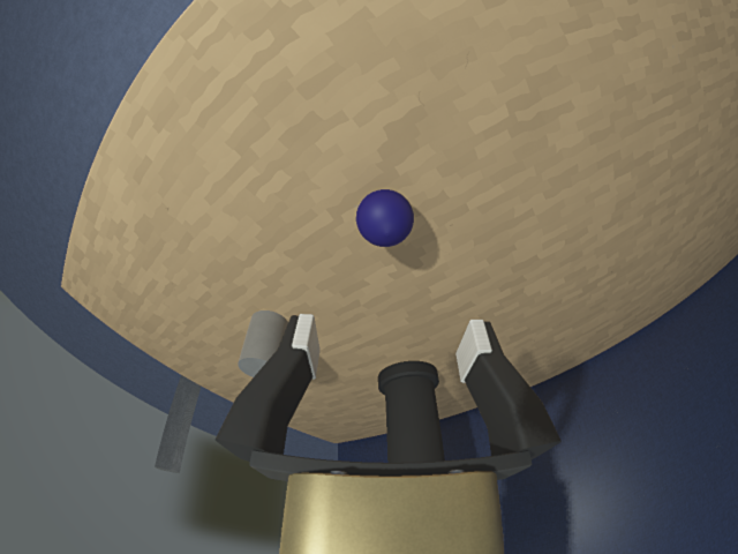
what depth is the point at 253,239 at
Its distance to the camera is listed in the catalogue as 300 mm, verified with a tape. 300 mm
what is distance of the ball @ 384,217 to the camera 232 mm
